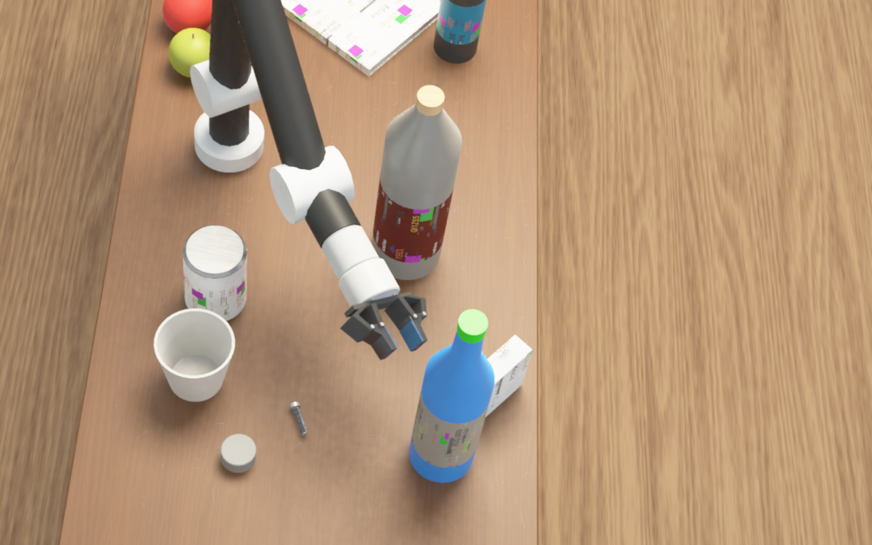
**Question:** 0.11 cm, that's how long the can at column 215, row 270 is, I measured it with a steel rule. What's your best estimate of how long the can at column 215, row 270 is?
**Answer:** Roughly 0.11 m. The 0.11 cm figure must have the wrong number or unit.

